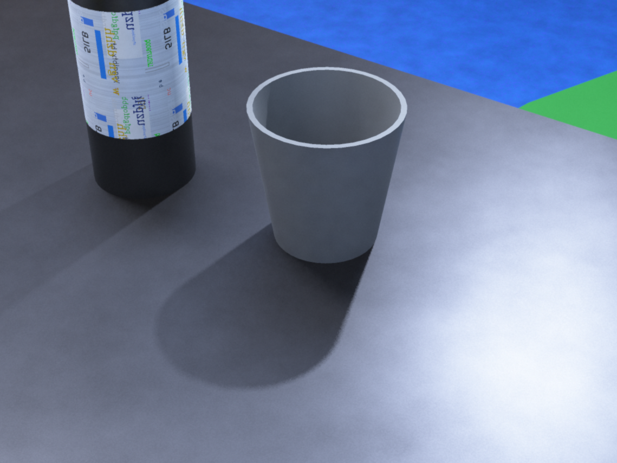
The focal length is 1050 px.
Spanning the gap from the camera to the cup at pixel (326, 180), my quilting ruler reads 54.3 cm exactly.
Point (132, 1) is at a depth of 56.3 cm.
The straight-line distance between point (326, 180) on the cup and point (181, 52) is 12.8 cm.
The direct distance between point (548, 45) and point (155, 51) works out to 206.4 cm.
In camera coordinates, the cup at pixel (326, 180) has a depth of 54.3 cm.
